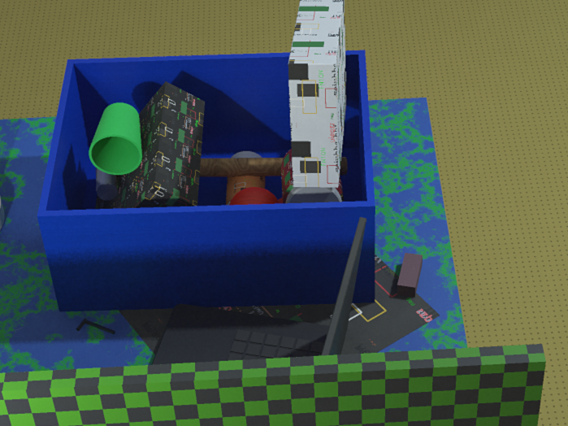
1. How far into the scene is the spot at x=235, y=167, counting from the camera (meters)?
Approximately 1.82 meters
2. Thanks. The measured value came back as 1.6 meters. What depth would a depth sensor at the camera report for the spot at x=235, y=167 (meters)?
1.6 meters
